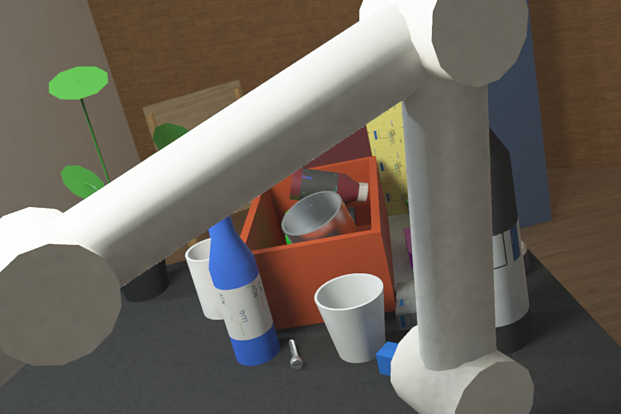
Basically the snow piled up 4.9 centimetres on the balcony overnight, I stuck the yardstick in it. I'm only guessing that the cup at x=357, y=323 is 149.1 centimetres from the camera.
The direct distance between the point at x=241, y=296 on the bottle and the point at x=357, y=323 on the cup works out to 15 centimetres.
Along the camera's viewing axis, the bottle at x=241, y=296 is 91.7 centimetres out.
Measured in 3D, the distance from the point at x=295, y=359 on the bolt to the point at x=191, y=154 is 47.7 centimetres.
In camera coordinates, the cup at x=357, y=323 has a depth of 87.6 centimetres.
